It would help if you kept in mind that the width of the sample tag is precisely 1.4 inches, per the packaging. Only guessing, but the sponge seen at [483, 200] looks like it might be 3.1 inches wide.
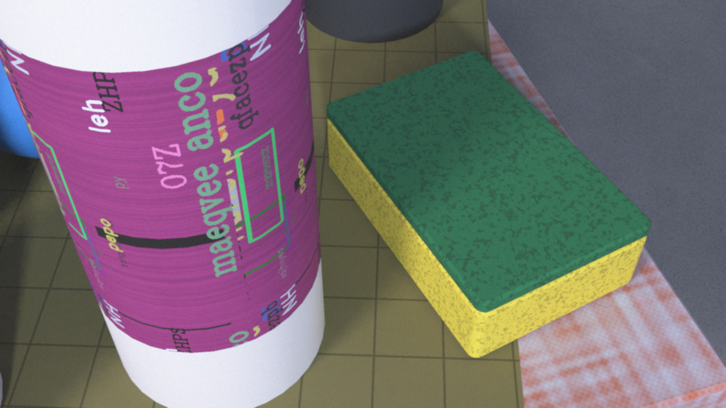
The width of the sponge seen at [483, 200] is 3.2 inches.
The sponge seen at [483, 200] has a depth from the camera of 12.3 inches.
